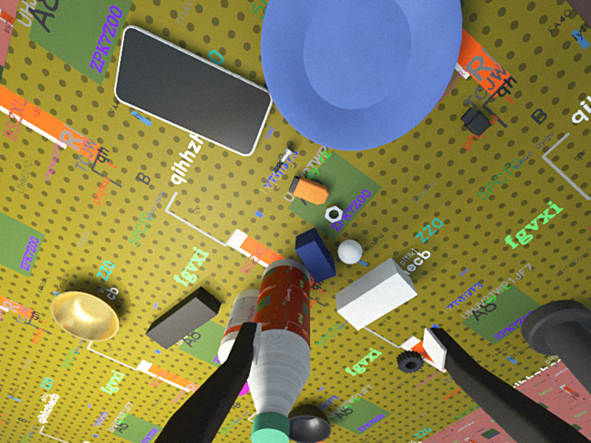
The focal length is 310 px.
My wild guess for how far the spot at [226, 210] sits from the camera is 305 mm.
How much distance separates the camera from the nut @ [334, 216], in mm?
approx. 371 mm

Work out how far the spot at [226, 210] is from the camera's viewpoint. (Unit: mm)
approx. 378 mm

